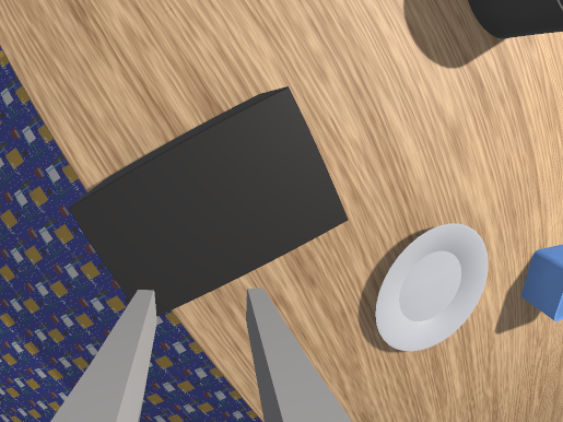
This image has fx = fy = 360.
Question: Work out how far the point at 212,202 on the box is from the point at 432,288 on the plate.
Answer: ~0.288 metres

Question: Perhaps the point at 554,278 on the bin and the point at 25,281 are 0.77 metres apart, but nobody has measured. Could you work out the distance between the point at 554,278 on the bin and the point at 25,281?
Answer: ~1.479 metres

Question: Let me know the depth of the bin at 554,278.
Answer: ~0.372 metres

